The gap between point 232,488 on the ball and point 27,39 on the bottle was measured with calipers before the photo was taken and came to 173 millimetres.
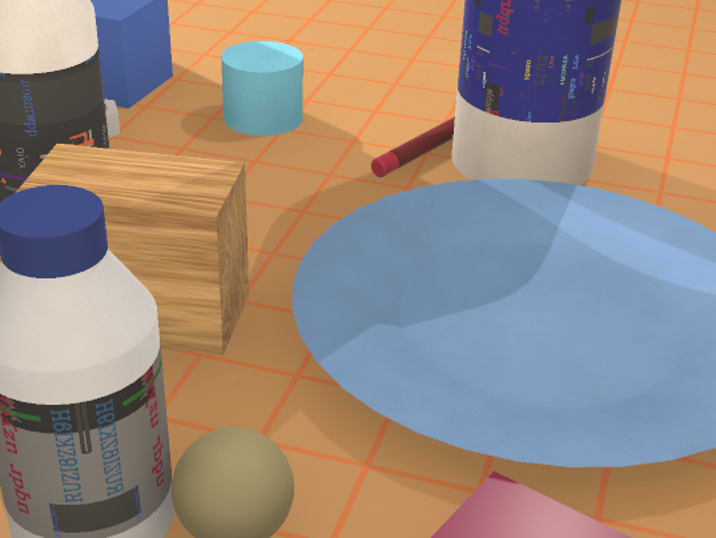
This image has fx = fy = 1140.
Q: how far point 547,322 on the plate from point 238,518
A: 152 millimetres.
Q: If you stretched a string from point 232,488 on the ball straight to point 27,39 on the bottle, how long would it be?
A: 173 millimetres.
